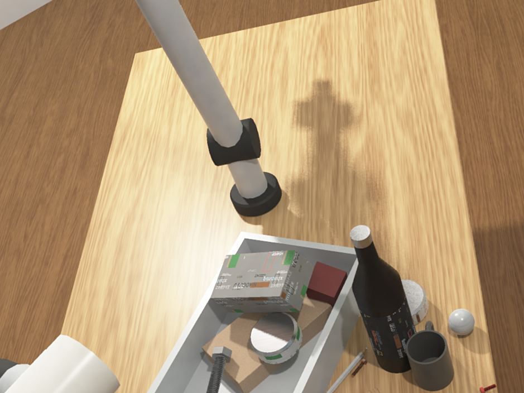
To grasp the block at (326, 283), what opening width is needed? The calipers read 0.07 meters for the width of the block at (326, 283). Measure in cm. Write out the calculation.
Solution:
Real span: about 7.0 cm (from the question)
Answer: 7.0 cm
